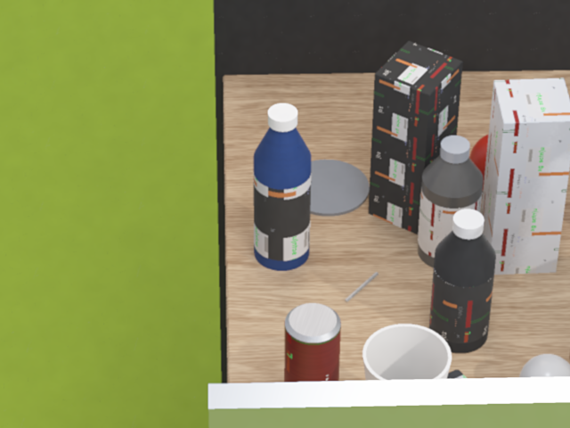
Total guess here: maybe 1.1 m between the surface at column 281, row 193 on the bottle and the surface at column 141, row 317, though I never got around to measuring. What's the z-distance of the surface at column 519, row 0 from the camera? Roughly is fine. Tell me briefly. Around 2.3 m.
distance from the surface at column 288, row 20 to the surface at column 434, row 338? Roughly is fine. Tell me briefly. Approximately 0.6 m.
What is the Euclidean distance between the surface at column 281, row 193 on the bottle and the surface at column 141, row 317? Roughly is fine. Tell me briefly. 1.2 m or so.
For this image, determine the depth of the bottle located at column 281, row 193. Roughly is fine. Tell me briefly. Somewhere near 2 m.
